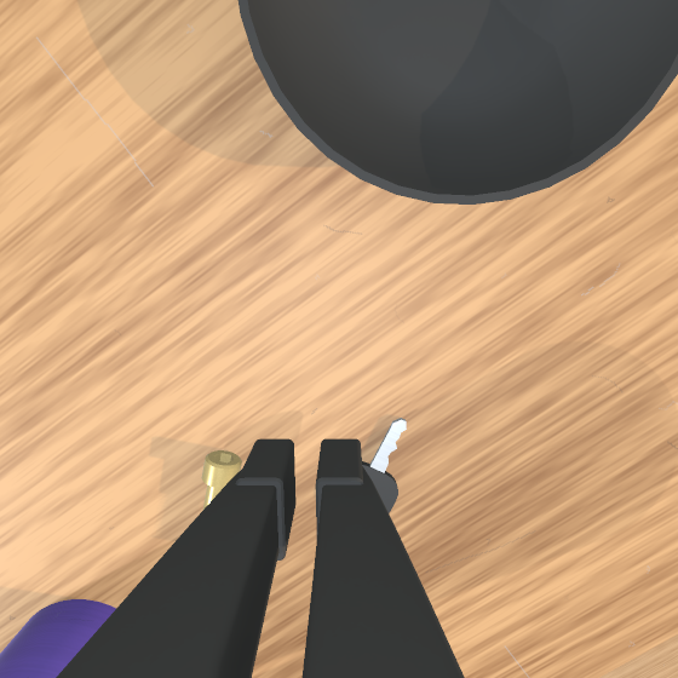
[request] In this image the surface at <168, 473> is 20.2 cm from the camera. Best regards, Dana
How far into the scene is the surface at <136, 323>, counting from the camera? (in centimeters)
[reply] ~19 cm
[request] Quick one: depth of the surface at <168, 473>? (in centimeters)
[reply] 20.2 cm
